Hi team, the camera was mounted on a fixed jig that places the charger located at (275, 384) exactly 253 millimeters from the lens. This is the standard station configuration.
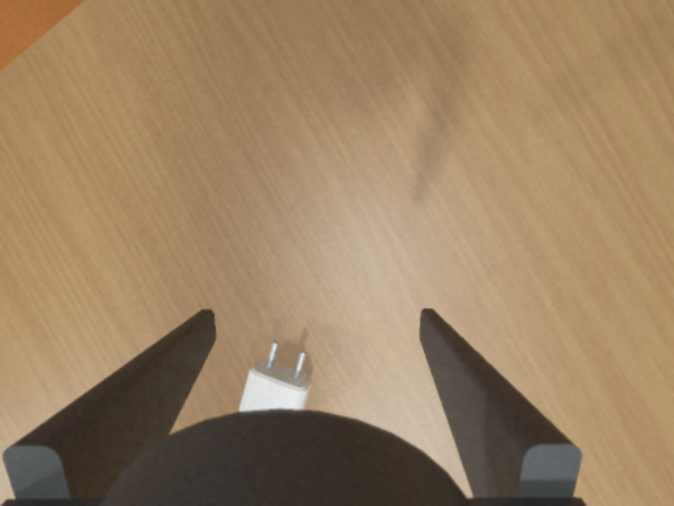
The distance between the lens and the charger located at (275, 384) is 253 millimeters.
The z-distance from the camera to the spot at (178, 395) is 139 millimeters.
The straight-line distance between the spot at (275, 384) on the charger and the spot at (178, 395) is 121 millimeters.
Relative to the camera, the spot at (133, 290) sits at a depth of 298 millimeters.
